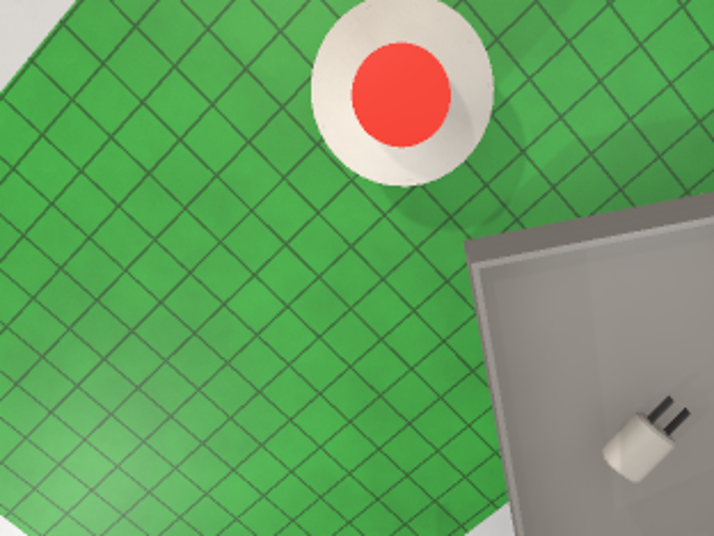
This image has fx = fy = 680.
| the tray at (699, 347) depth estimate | 0.363 m |
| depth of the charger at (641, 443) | 0.357 m |
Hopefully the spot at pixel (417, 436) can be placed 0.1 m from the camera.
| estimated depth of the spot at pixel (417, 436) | 0.392 m |
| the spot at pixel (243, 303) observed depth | 0.379 m |
